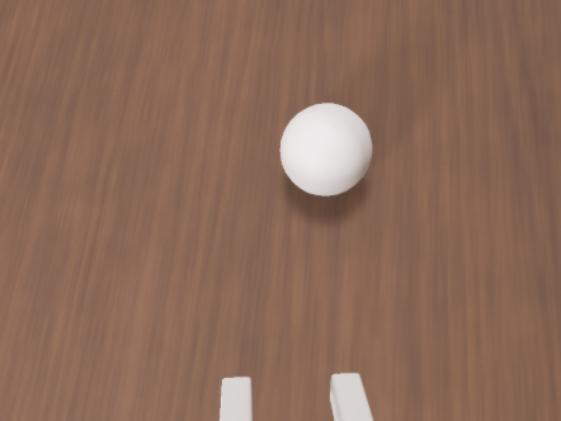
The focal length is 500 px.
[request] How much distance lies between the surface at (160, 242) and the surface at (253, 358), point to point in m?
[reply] 0.067 meters.
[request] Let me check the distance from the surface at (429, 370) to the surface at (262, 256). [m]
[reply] 0.085 meters.
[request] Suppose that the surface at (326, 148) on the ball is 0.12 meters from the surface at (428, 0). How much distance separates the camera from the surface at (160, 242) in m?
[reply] 0.222 meters.
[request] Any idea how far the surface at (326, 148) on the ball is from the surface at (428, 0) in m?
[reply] 0.12 meters.
